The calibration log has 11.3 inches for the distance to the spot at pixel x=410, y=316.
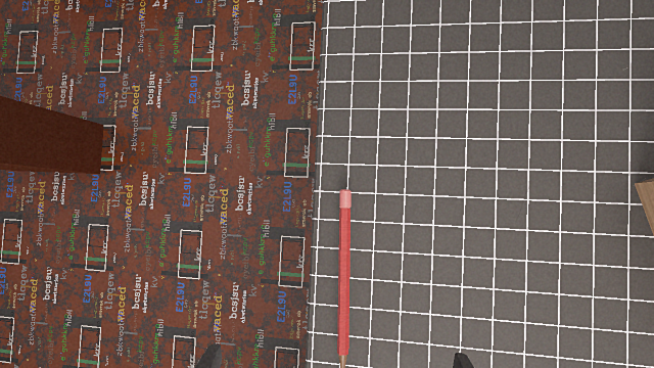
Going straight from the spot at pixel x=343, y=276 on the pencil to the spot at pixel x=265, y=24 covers 39.4 inches.
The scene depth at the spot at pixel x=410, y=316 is 11.3 inches.
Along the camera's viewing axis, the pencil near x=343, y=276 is 11.4 inches out.
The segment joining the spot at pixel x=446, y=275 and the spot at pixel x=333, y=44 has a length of 7.3 inches.
